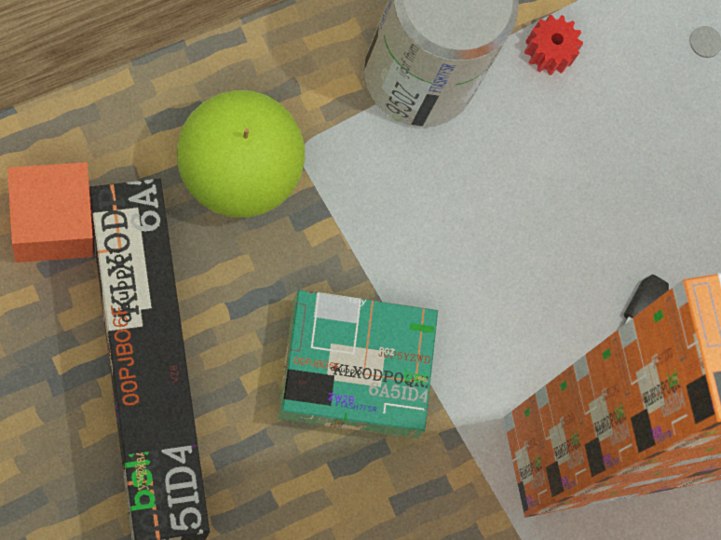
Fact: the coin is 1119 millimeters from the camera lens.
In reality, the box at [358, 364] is 78 millimeters wide.
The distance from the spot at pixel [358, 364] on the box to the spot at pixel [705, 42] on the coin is 296 millimeters.
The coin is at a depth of 1119 millimeters.
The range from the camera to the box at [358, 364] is 1006 millimeters.
